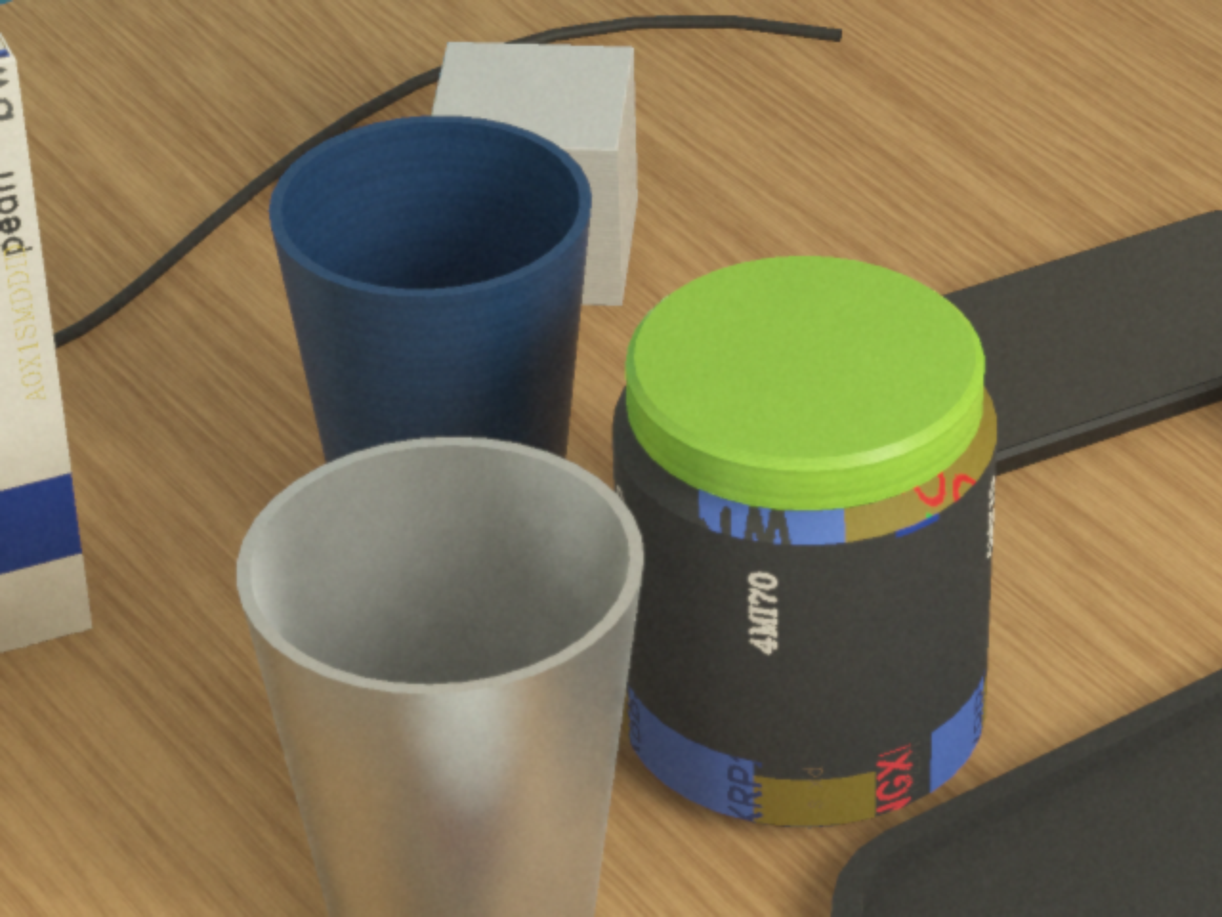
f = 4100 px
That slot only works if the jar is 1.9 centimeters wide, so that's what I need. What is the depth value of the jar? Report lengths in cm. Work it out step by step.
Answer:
Real span ~ 8.1 cm
Edges: (642, 541), (991, 541)
Apparent span = 991 - 642 = 349 px
Depth = focal length * real span / apparent span = 4100 * 8.1 / 349 = 95.2 cm
